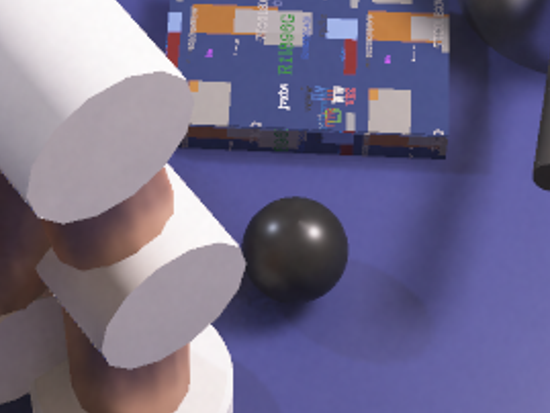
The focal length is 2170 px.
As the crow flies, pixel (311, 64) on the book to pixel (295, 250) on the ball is 17.5 cm.
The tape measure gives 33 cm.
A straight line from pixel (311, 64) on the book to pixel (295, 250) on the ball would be 33 cm long.
